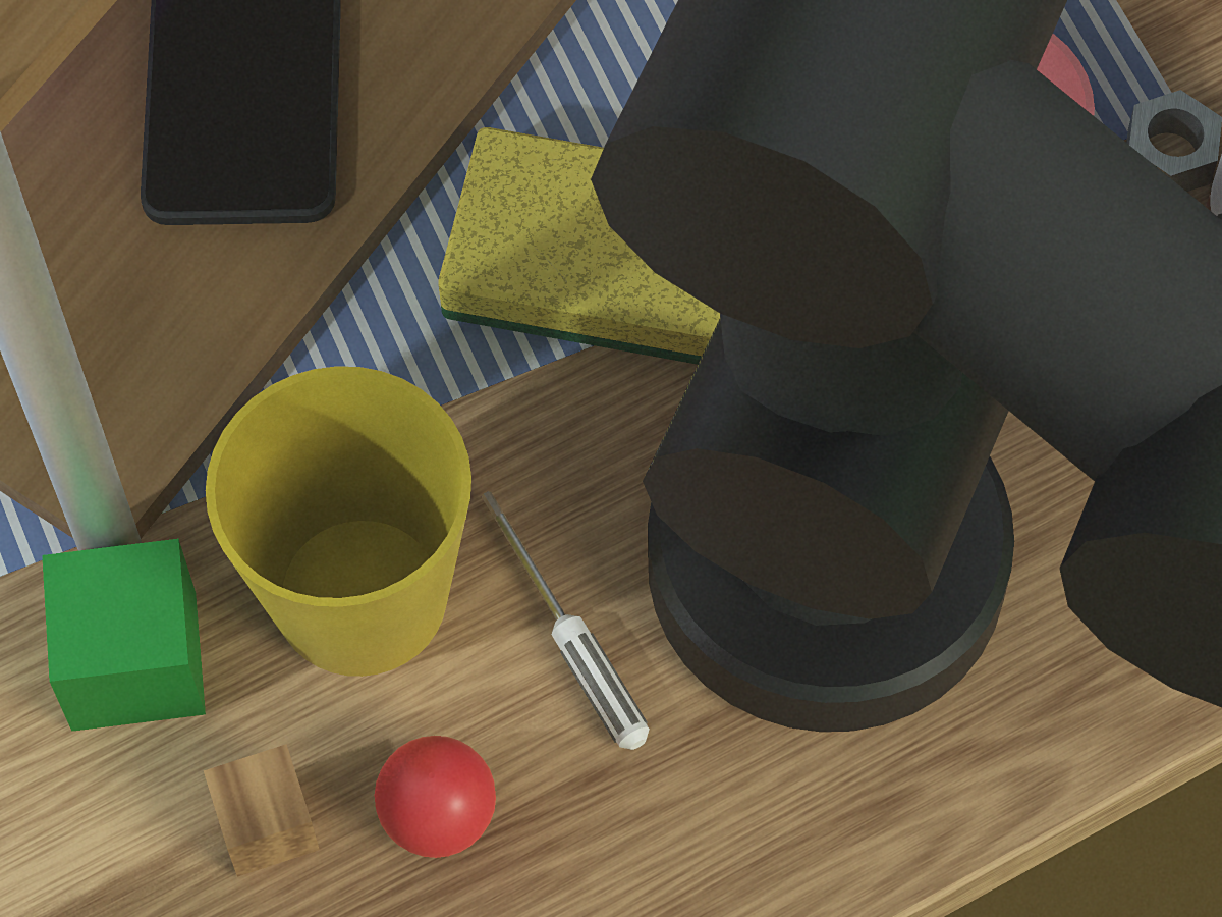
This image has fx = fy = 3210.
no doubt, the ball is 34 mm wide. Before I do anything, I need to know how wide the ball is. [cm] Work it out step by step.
Actual span = 3.4 cm (as stated)
No estimate is needed, so the answer is 3.4 cm.
